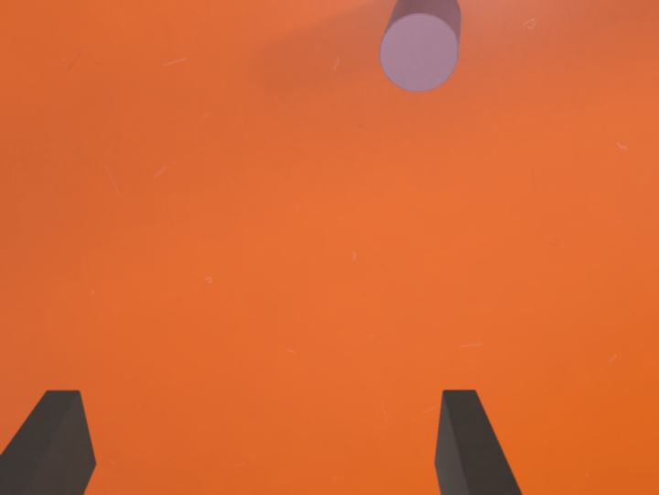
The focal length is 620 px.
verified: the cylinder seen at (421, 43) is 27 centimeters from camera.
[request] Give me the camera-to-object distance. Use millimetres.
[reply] 270
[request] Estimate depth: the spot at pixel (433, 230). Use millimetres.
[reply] 389
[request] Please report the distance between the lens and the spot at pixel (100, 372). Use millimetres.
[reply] 539
